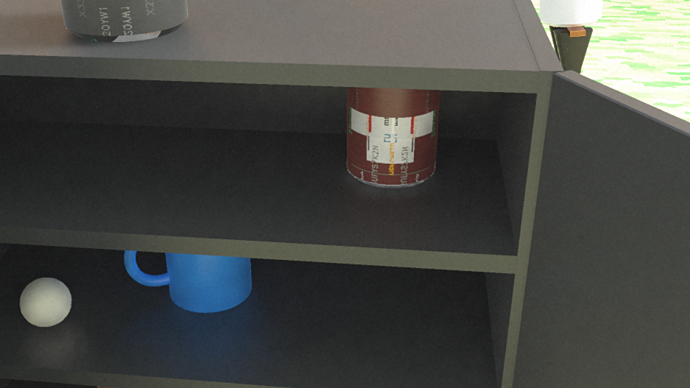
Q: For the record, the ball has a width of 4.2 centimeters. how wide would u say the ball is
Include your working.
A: Physical span ≈ 4.2 cm (given)
There's nothing to calculate: the width is 4.2 cm.
